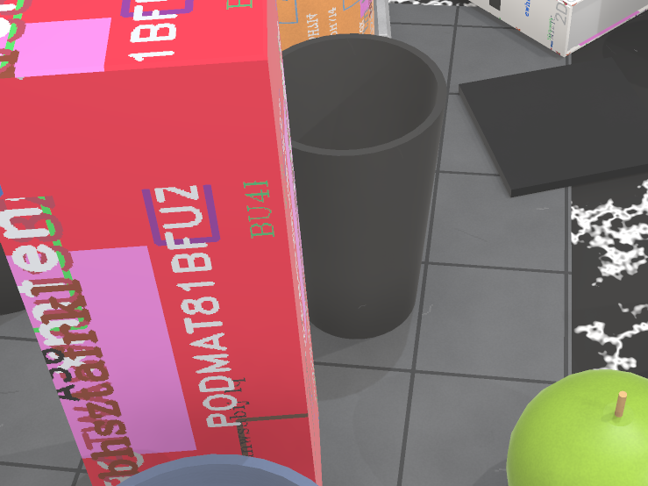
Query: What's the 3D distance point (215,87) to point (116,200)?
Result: I get 3.9 centimetres.
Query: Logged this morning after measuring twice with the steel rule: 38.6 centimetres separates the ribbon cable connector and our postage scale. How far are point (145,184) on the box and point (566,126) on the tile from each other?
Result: Roughly 32.6 centimetres.
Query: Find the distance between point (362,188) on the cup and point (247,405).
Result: I get 10.5 centimetres.
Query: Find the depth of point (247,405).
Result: Maybe 30.5 centimetres.
